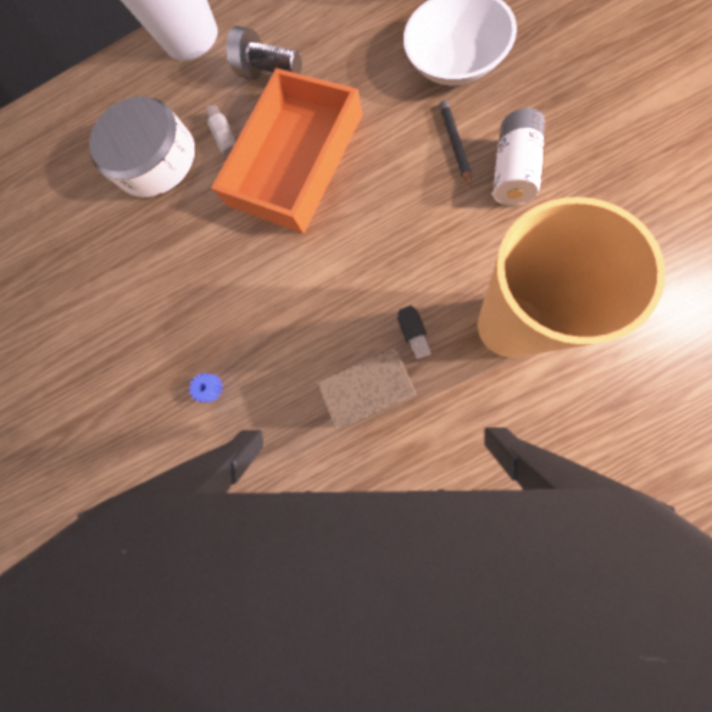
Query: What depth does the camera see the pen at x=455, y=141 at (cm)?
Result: 27.6 centimetres.
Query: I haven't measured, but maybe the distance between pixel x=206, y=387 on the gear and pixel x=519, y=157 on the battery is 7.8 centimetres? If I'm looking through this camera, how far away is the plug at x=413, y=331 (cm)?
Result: 25.3 centimetres.
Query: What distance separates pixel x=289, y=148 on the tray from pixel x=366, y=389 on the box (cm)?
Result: 23.7 centimetres.
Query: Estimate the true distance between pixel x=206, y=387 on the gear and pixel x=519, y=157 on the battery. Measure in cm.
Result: 29.7 centimetres.
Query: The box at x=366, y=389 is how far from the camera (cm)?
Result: 23.2 centimetres.
